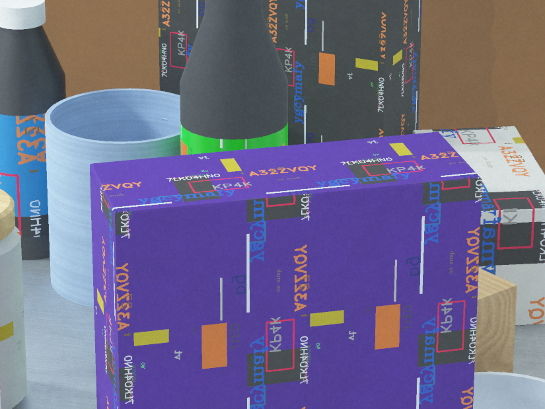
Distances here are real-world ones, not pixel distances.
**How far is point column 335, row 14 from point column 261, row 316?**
Roughly 38.1 centimetres in a straight line.

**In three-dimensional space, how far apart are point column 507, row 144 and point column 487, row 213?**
It comes to 10.4 centimetres.

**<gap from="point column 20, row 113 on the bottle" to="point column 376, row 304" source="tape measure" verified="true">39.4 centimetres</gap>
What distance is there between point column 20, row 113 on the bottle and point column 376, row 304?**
From what you told me, 39.4 centimetres.

